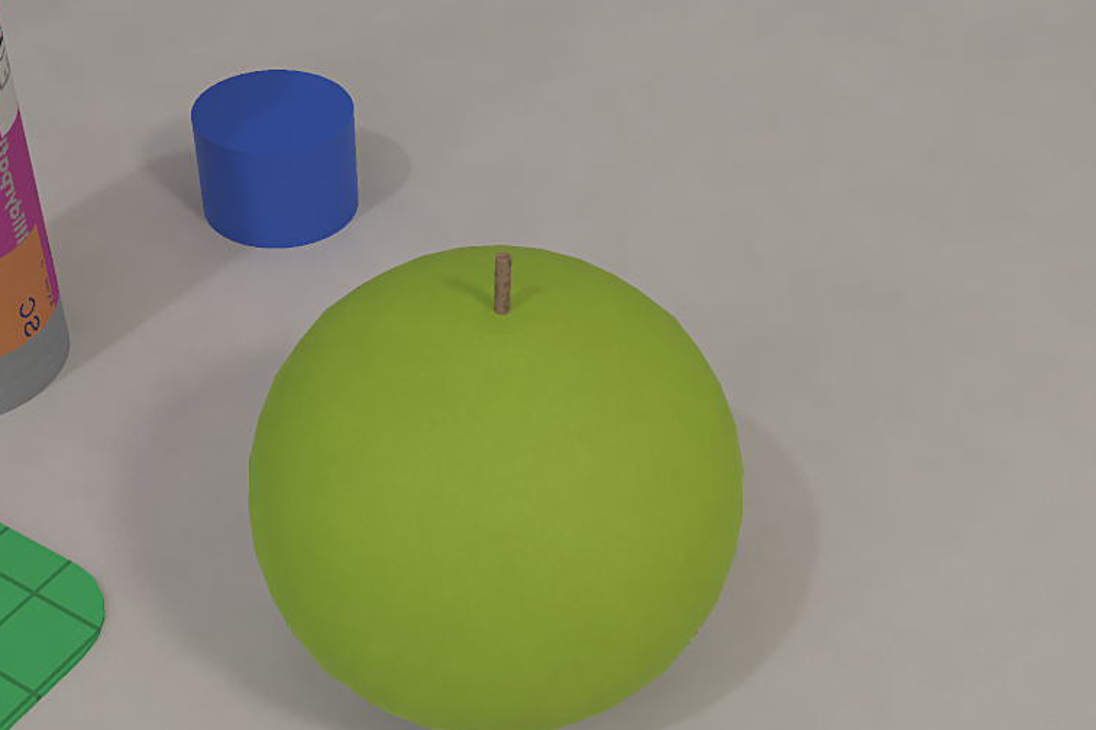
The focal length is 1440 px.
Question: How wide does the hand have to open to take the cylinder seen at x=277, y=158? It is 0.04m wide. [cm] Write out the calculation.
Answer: Real span ≈ 4.0 cm (given)
No estimate is needed, so the answer is 4.0 cm.
